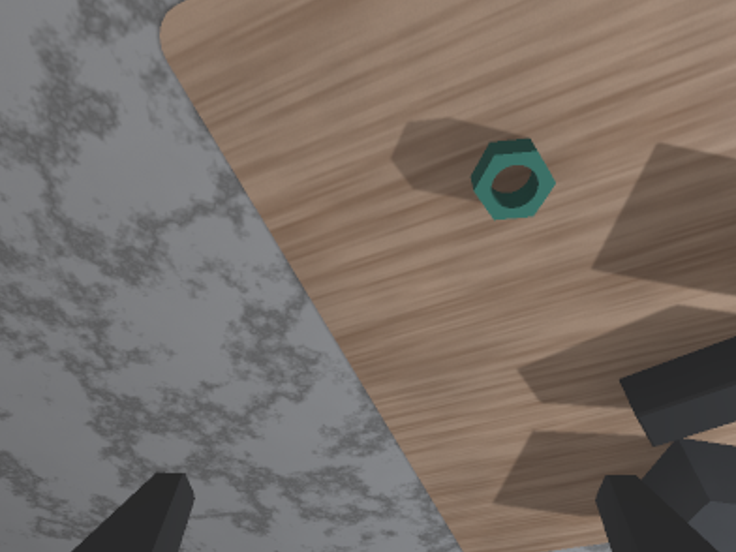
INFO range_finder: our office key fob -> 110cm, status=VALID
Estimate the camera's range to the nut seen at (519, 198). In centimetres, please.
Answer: 19.2cm.
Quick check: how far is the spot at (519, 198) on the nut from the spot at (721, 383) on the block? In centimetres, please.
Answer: 12.9cm.
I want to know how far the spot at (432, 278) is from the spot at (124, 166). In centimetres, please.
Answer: 13.5cm.
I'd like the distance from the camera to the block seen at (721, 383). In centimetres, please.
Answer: 21.6cm.
